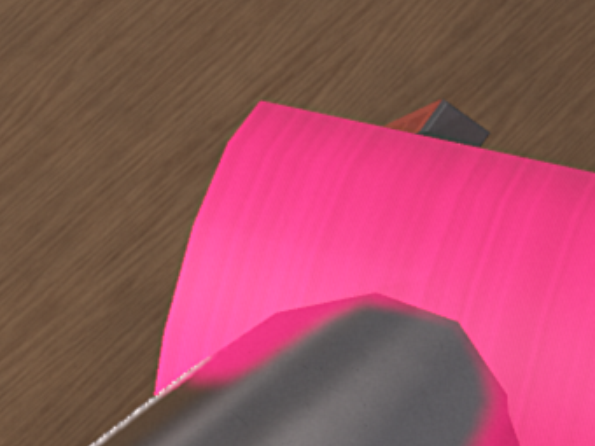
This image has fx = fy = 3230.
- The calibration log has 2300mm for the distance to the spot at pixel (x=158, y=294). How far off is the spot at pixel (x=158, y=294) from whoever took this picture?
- 2300mm.
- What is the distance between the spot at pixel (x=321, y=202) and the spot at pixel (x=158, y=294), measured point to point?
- 1601mm.
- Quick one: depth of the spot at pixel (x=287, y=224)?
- 700mm.
